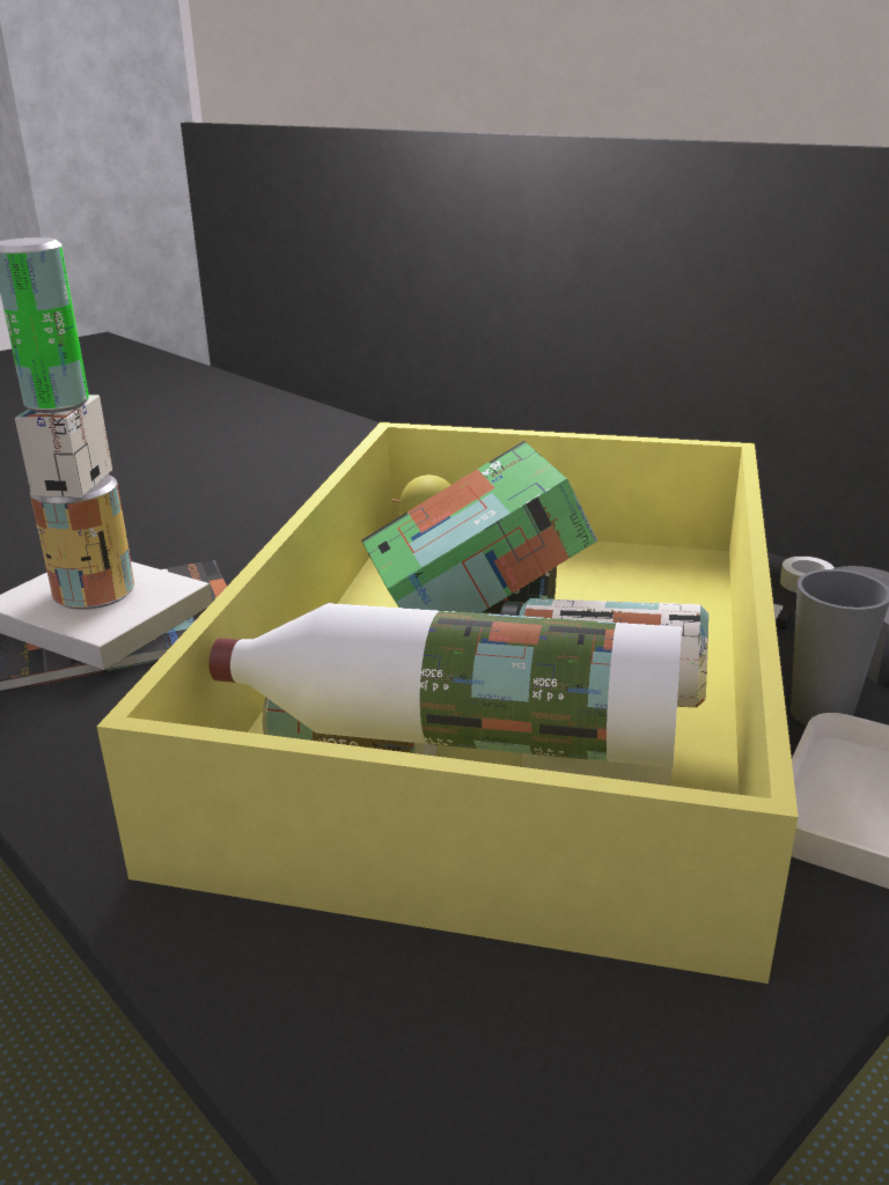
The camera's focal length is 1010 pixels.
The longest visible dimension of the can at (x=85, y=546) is 10.4 cm.
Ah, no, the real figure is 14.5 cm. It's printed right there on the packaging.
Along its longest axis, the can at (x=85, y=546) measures 14.5 cm.
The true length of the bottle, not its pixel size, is 43.4 cm.
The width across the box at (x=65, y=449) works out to 10.6 cm.
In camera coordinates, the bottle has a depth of 86.2 cm.
